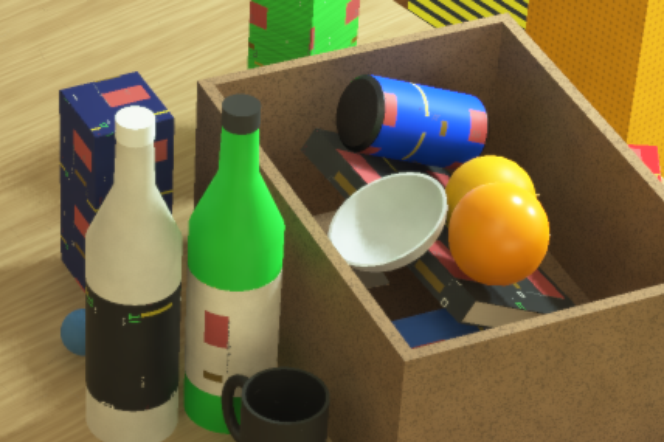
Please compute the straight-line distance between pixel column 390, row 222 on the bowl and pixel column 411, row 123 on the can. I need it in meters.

I'd say 0.1 metres.

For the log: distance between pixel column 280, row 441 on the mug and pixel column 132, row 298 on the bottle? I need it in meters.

Just about 0.16 metres.

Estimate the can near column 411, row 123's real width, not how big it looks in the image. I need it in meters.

That'd be about 0.06 metres.

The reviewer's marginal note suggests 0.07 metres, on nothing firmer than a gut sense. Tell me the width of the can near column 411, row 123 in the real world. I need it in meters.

Around 0.06 metres across.

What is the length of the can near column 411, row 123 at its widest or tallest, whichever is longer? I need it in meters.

I'd say 0.13 metres.

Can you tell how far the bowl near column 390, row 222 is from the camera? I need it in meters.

It's 2.31 metres away.

